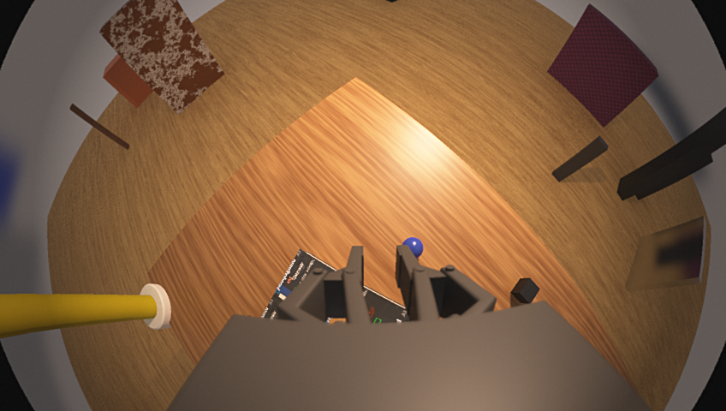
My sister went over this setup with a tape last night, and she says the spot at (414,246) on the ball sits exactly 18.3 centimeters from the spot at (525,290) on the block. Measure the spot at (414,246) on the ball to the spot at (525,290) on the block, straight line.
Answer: 18.3 centimeters
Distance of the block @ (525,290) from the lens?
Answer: approx. 27.8 centimeters
